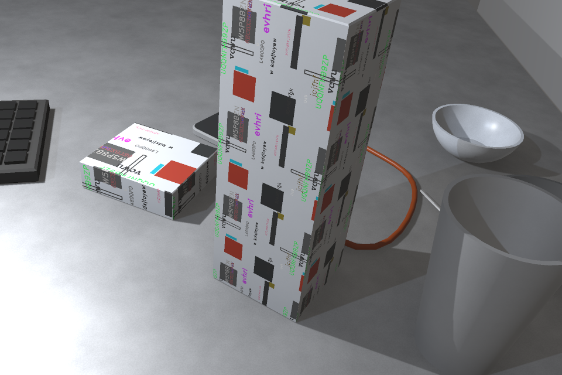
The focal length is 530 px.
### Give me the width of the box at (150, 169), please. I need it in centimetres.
Just about 9.7 centimeters.

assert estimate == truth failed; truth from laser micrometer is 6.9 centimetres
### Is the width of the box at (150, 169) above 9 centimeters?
No.

